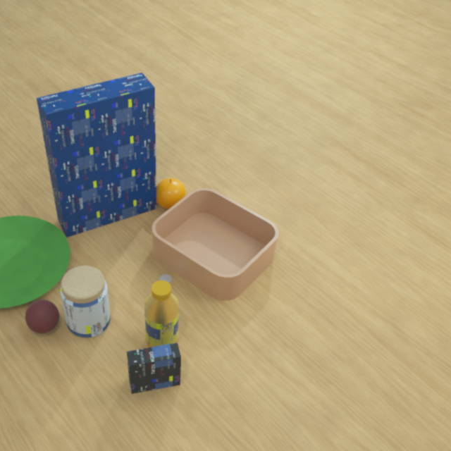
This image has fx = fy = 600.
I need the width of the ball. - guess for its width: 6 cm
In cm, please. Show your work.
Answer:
Depth: about 98.6 cm
Edge pixels: (25, 316), (58, 316)
Size in pixels = 58 - 25 = 33 px
Physical size = depth * size in pixels / focal length = 98.6 * 33 / 600 = 5.4 cm
